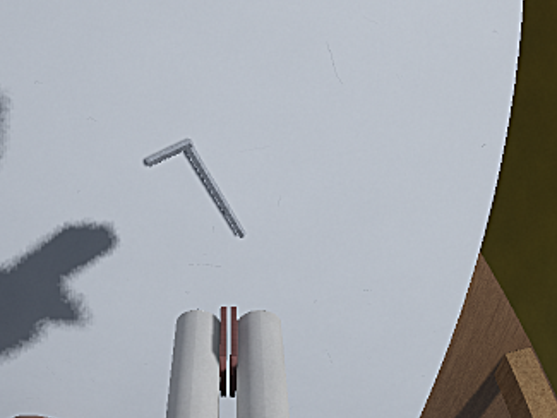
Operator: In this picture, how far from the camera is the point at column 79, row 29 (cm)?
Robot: 17.6cm
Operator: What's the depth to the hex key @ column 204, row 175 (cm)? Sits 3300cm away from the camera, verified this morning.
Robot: That 3300cm doesn't fit this picture. I'd estimate 22.3cm.
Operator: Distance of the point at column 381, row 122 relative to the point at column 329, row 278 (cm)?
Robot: 10.6cm
